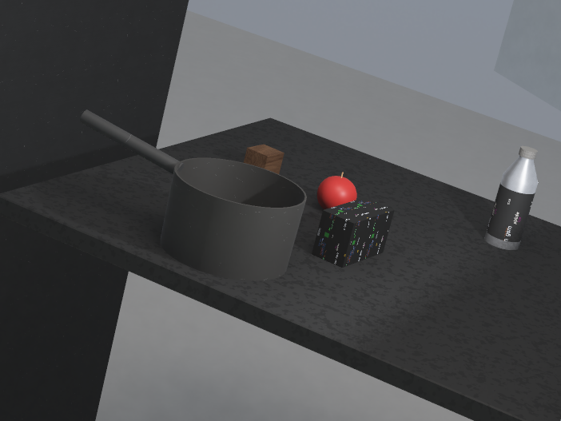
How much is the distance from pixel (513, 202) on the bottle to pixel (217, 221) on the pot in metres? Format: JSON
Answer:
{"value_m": 0.65}
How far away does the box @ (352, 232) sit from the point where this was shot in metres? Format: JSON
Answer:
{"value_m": 2.46}
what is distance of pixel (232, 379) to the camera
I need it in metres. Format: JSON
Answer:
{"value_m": 4.02}
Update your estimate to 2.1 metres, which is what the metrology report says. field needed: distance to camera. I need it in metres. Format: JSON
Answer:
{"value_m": 2.1}
